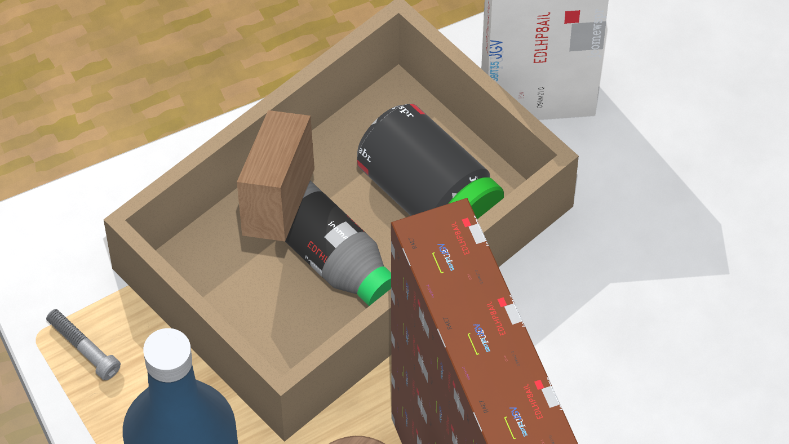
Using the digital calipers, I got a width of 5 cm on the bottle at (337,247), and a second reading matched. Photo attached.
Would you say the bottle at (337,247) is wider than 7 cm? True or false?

false

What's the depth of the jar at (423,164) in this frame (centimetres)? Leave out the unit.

226

